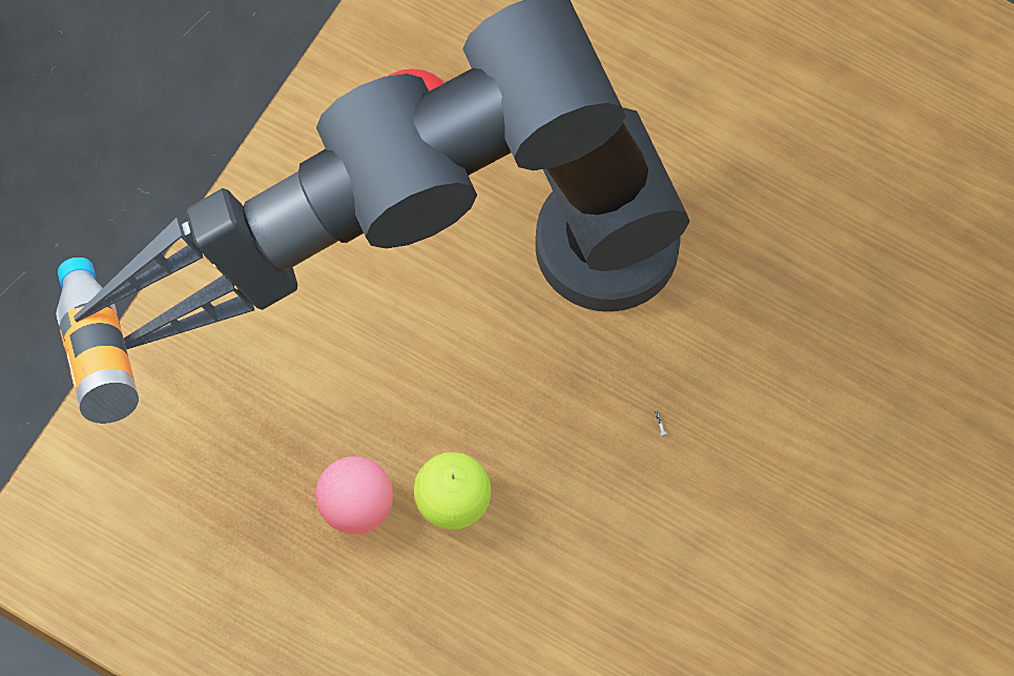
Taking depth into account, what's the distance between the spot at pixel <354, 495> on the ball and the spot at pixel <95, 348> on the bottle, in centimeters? 29
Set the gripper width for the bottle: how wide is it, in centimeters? 5
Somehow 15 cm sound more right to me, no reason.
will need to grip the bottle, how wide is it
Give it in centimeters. 5
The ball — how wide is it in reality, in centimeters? 7
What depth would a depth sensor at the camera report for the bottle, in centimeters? 346
